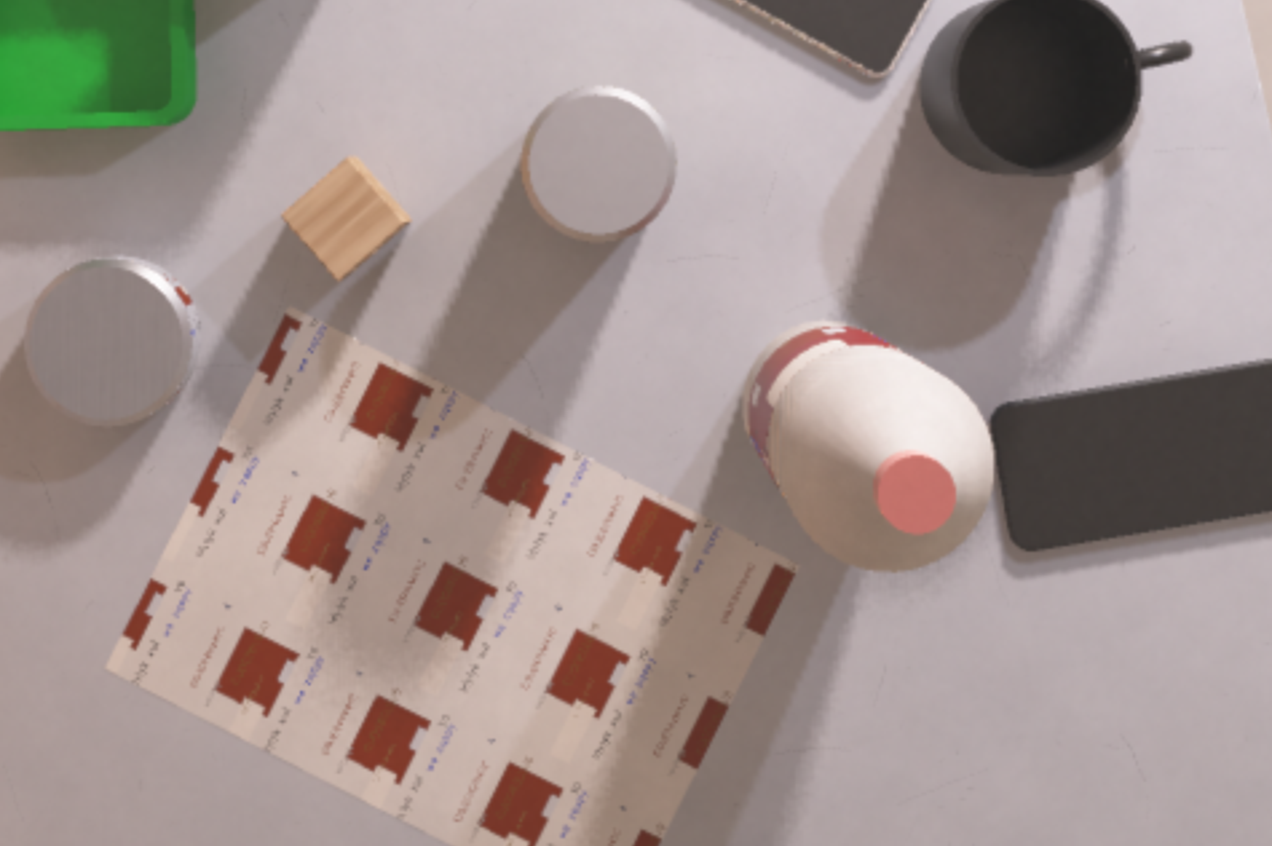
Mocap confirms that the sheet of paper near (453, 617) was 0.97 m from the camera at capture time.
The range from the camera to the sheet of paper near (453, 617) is 0.97 m.
